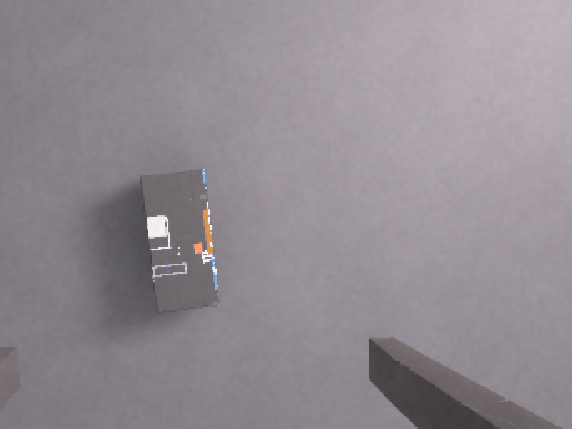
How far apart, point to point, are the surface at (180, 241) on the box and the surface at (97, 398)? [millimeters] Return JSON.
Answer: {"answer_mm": 167}
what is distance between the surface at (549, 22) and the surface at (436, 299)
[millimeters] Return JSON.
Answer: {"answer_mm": 255}
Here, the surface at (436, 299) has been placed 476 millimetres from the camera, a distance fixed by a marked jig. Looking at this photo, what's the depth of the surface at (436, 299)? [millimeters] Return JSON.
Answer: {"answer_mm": 476}
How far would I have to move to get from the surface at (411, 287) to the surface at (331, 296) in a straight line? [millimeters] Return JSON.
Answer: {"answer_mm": 73}
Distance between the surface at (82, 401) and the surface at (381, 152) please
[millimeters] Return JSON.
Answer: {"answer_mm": 339}
